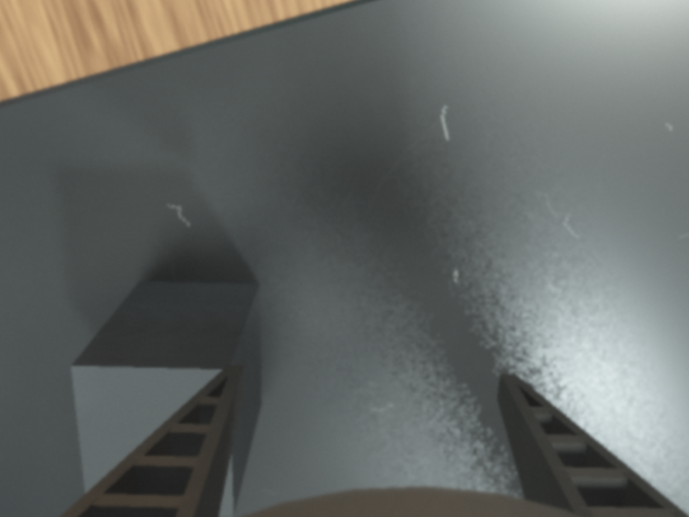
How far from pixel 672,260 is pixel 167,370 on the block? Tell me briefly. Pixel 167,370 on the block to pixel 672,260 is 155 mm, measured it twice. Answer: I get 155 mm.
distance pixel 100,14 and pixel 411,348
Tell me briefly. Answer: Straight line: 779 mm.
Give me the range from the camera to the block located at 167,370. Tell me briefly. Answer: That's 173 mm.
